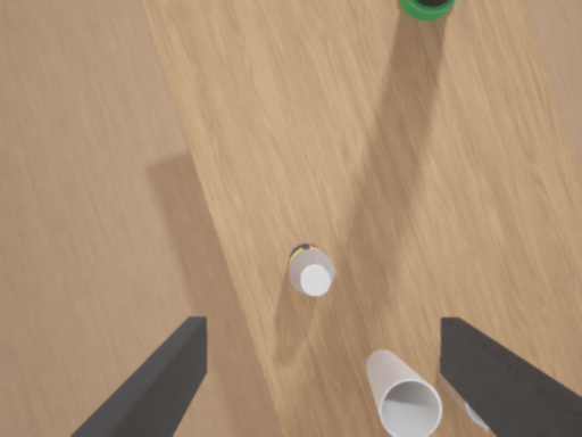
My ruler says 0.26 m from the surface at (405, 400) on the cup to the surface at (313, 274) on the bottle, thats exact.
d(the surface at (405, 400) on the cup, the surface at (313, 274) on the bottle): 0.26 m
